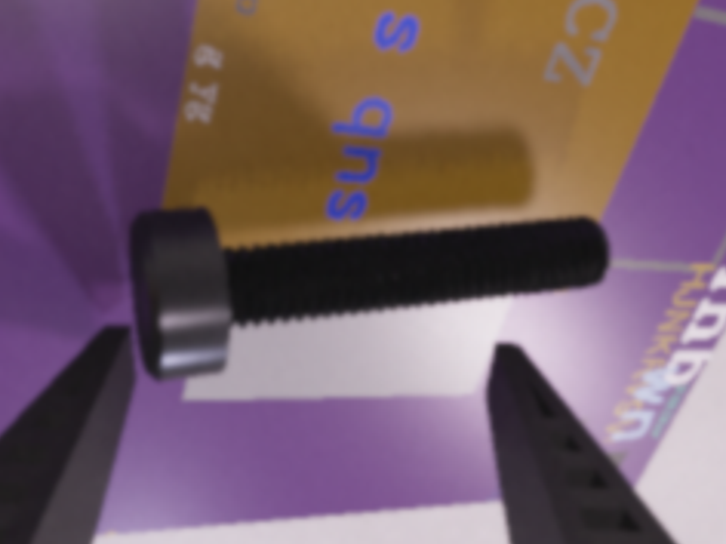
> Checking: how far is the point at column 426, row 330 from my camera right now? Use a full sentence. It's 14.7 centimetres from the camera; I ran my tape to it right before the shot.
The camera sees the point at column 426, row 330 at a depth of 14.7 centimetres.
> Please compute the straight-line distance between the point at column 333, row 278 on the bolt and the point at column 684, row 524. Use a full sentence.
The vector from the point at column 333, row 278 on the bolt to the point at column 684, row 524 has a length of 22.8 centimetres.
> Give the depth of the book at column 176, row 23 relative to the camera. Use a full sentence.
The range from the camera to the book at column 176, row 23 is 10.3 centimetres.
